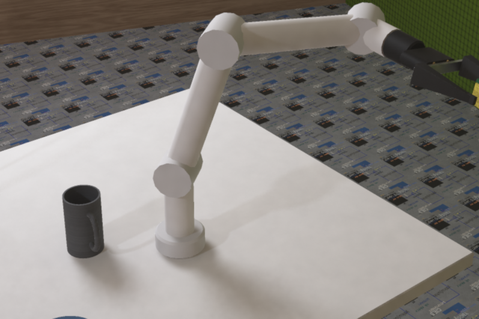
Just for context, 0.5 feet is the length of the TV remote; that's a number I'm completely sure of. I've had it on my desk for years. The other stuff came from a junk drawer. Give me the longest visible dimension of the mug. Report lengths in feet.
0.4 feet
